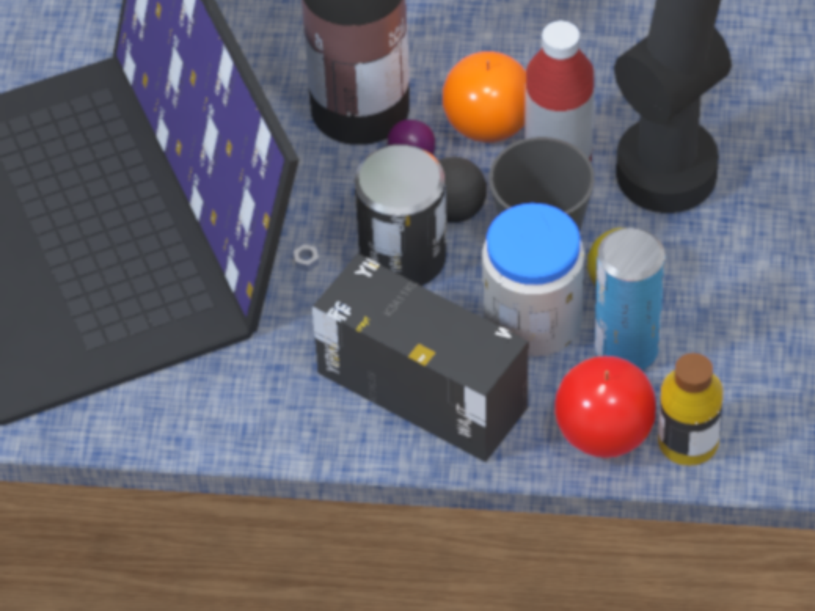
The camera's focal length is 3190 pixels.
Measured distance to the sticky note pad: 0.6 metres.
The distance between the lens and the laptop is 2.73 metres.
